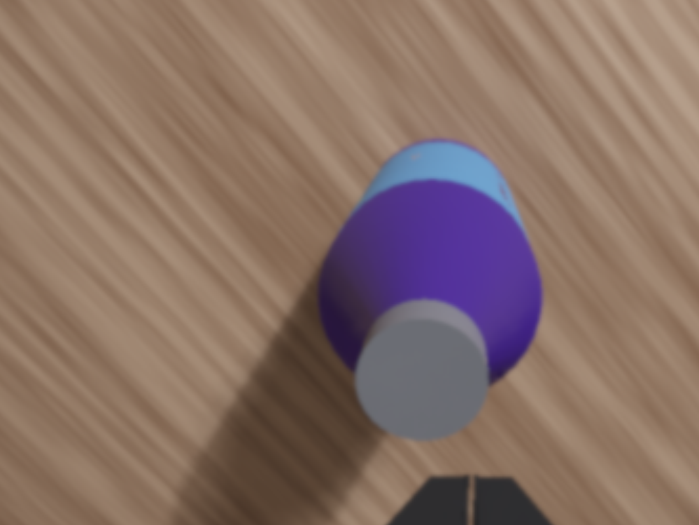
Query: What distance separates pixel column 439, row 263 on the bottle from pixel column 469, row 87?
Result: Approx. 0.159 meters
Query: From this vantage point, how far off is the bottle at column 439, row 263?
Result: Approx. 0.189 meters
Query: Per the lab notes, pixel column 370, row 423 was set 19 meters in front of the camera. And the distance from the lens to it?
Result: It looks closer to 0.376 meters, so I'd double-check that 19 meters.
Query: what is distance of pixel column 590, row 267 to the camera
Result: Approx. 0.338 meters
